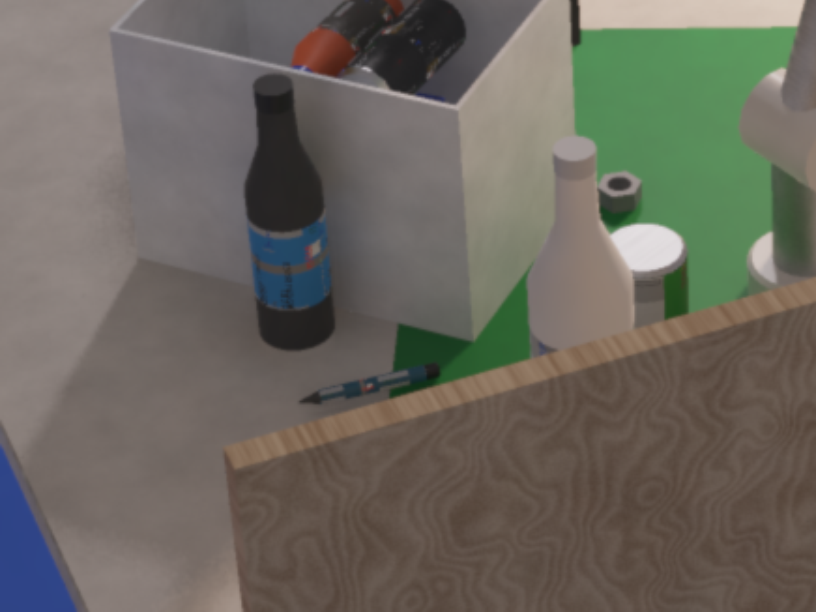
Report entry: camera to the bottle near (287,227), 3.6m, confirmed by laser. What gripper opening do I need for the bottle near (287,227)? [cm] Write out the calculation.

Distance ~ 360.0 cm (your figure)
Edge pixels: (248, 215), (323, 208)
Apparent size = sqrt((323 - 248)**2 + (215 - 208)**2) = 75 px
Focal length ~ 3700 px
Physical size = distance * apparent size / focal length = 360.0 * 75 / 3700 = 7.3 cm
